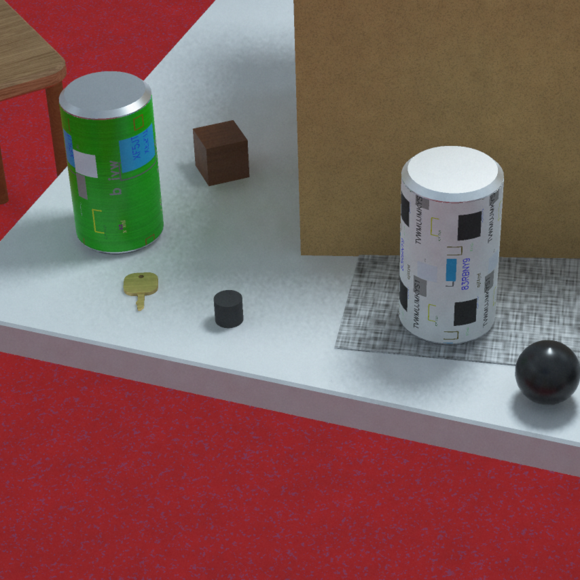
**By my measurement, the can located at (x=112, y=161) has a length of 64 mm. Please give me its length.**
64 mm

